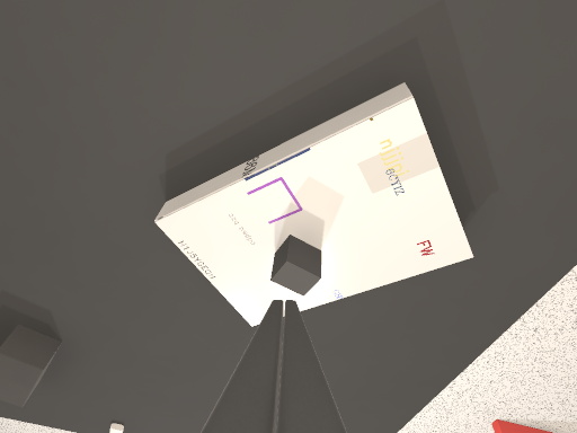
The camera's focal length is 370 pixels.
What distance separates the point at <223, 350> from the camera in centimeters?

36.6

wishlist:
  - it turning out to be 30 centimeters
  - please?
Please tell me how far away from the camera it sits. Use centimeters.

36.6

